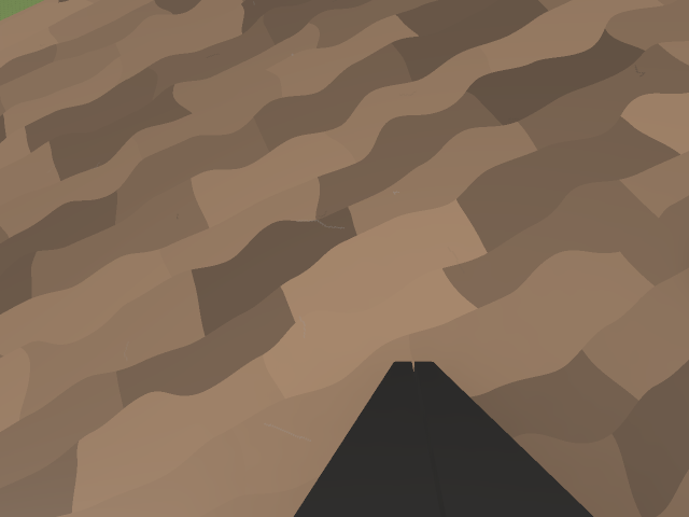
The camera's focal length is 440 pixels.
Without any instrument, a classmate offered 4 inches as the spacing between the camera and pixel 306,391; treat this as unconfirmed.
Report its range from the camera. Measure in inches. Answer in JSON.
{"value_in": 3.8}
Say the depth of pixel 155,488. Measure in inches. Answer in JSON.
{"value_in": 3.7}
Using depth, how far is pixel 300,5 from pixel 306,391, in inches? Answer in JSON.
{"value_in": 5.1}
